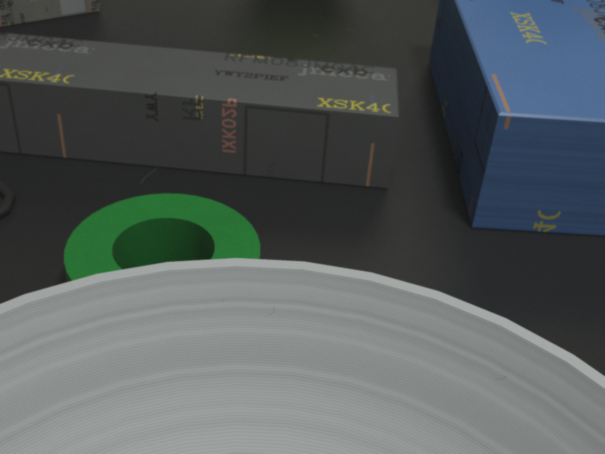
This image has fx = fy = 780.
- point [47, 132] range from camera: 12 inches.
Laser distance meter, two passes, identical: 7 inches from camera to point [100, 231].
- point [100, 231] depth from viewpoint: 7 inches.
